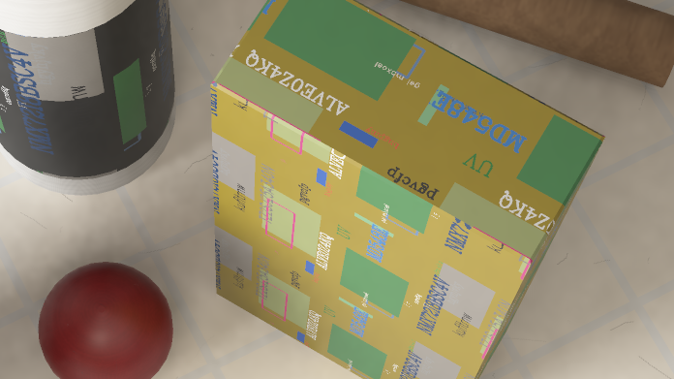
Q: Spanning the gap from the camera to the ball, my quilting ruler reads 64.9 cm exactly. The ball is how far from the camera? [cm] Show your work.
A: Distance = 64.9 cm, as given
No estimate is needed, so the answer is 64.9 cm.
